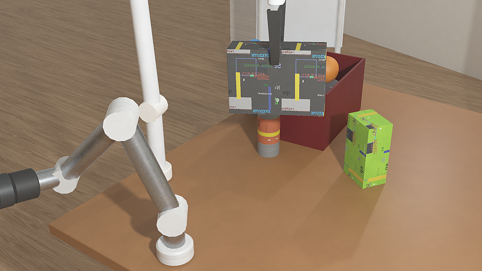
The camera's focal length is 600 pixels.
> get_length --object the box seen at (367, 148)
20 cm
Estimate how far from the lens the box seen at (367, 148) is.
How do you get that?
True span = 20.0 cm (given)
Endpoints: (364, 188), (371, 109)
Span in pixels = √((371 − 364)² + (188 − 109)²) = 79 px
Distance from the camera = focal length × true span ÷ span in pixels = 600 × 20.0 ÷ 79 = 151.9 cm
